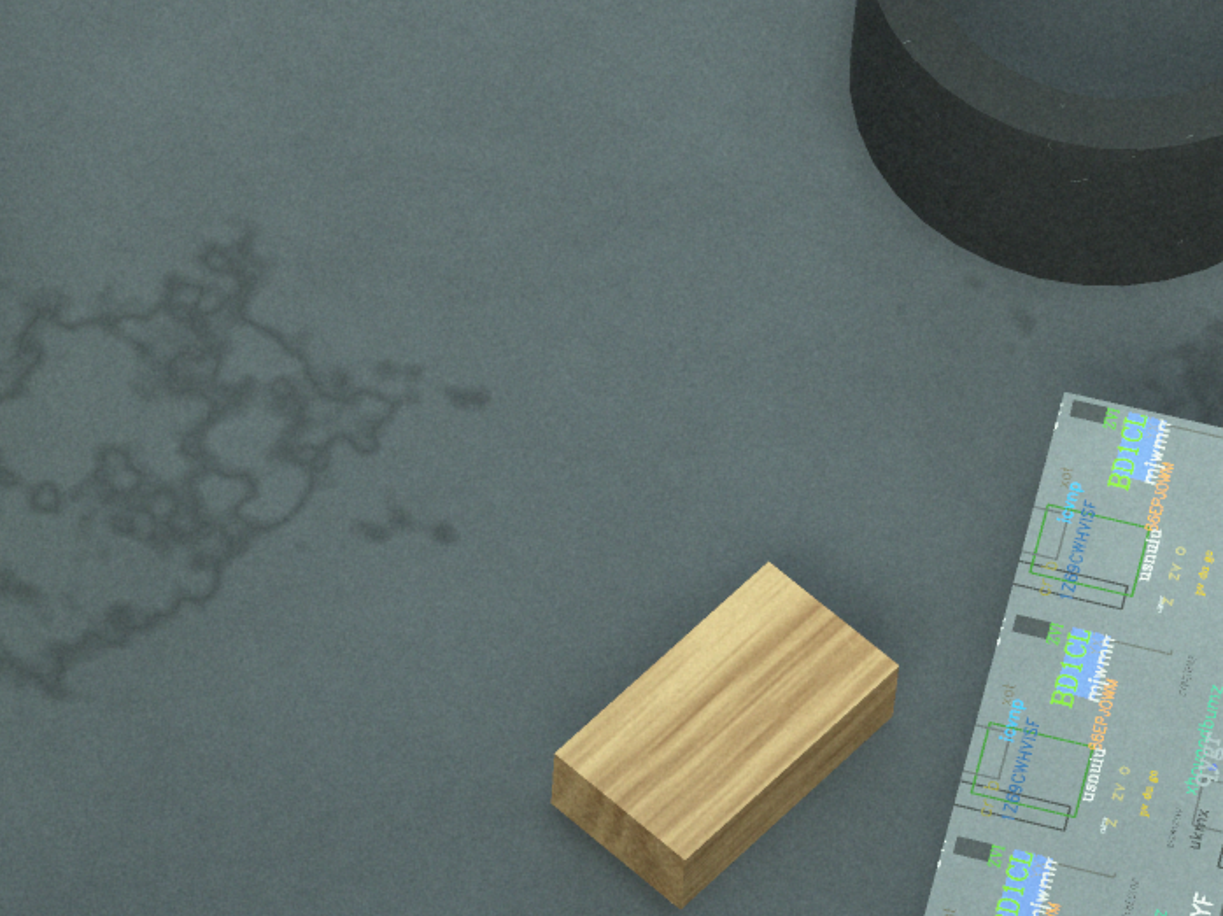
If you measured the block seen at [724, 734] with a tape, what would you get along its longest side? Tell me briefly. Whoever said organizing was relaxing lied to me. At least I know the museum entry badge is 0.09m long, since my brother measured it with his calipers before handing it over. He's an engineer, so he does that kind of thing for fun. 0.06m or so.
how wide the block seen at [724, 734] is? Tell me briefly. My estimate is 0.04m.
